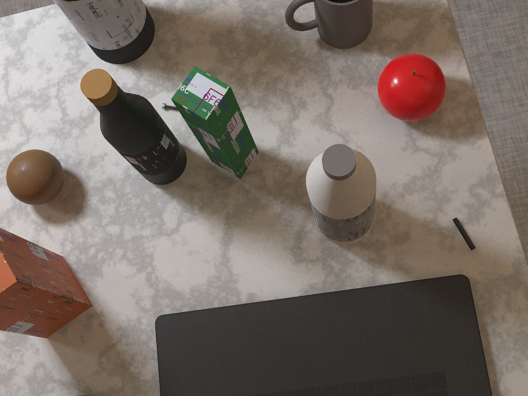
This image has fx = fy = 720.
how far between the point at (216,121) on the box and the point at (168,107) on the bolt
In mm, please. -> 212 millimeters
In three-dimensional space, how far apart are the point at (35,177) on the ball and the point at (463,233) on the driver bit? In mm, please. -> 492 millimeters
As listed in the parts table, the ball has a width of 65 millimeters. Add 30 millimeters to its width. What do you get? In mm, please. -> 95 millimeters
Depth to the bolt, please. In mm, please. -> 892 millimeters
